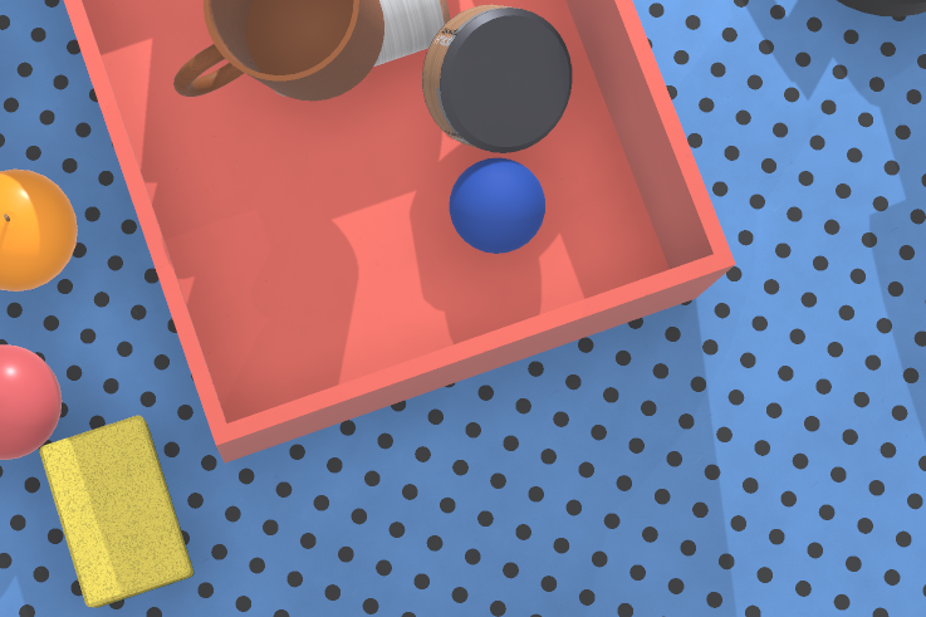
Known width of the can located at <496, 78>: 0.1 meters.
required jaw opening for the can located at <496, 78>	0.1 meters
